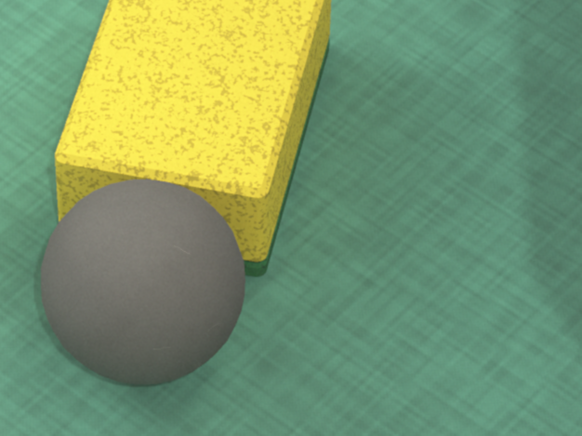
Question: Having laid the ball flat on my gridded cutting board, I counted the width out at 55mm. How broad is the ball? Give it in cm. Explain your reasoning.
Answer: Real size: about 5.5 cm (from the question)
Answer: 5.5 cm
